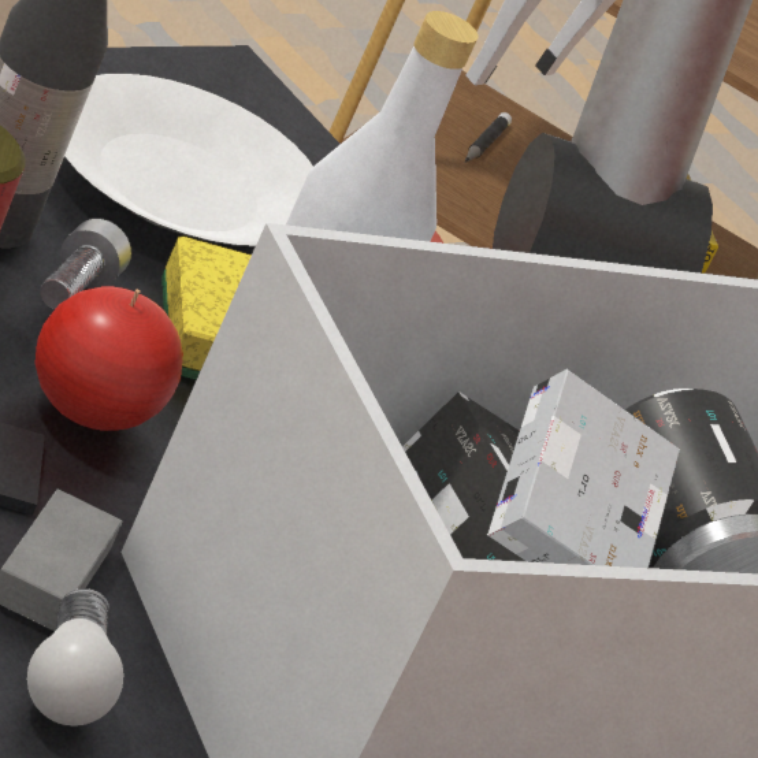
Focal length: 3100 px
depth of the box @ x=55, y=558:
1.59 m
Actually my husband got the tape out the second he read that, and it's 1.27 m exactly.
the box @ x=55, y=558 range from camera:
1.27 m
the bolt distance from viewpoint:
1.46 m
